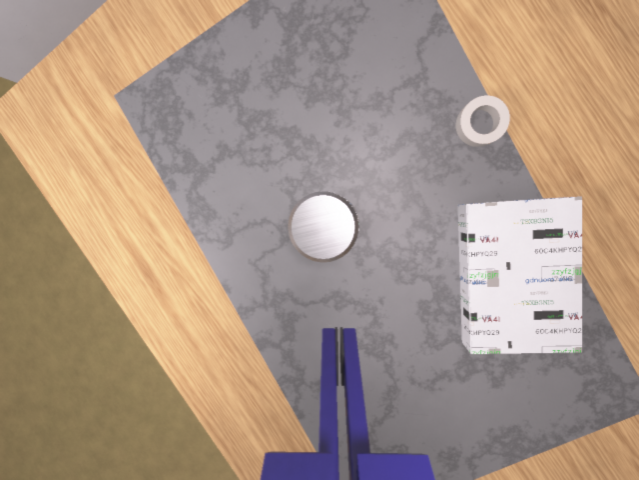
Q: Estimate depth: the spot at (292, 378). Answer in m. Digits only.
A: 0.452
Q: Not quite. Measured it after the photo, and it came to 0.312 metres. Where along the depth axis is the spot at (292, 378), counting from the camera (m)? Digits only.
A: 0.312
